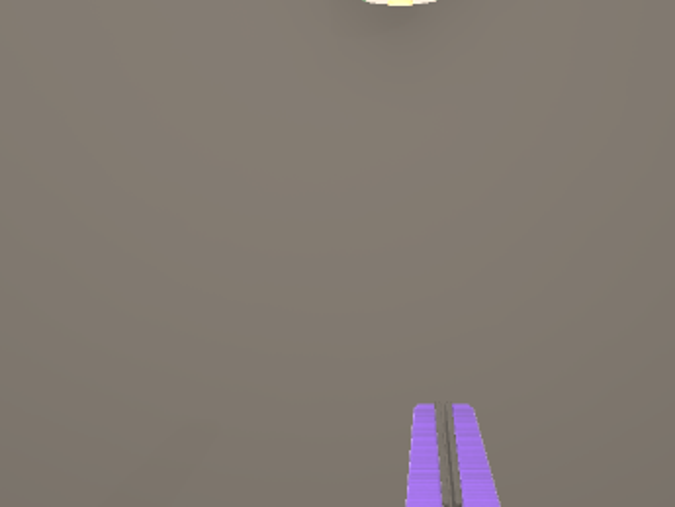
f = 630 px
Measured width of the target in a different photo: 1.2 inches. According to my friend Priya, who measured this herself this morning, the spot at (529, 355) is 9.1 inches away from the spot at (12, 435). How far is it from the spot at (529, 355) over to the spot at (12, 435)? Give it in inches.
9.1 inches

